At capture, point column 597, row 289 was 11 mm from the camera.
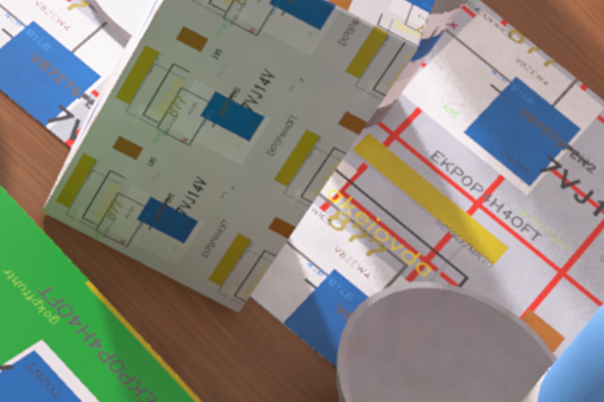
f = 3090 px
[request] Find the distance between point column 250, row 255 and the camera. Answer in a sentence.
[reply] The depth is 1223 mm.
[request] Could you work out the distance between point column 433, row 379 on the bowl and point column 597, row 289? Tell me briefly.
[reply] Around 111 mm, point to point.
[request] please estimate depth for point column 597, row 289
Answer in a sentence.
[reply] 11 mm can't be right. It looks like about 1338 mm.
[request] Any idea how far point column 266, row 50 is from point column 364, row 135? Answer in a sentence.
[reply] My estimate is 199 mm.
